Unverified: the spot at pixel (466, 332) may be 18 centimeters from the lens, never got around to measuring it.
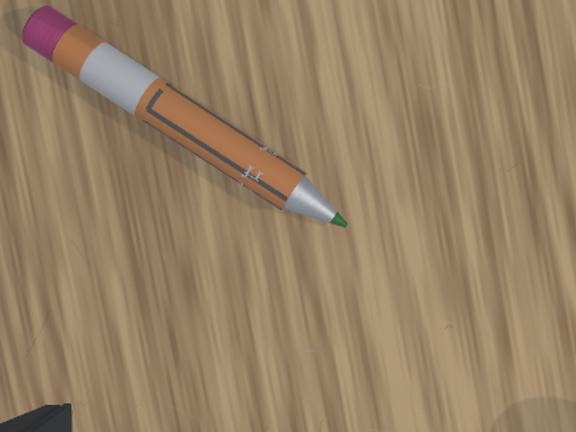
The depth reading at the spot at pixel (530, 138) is 31 centimeters.
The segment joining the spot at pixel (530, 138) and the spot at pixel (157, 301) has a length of 15 centimeters.
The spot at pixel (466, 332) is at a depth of 32 centimeters.
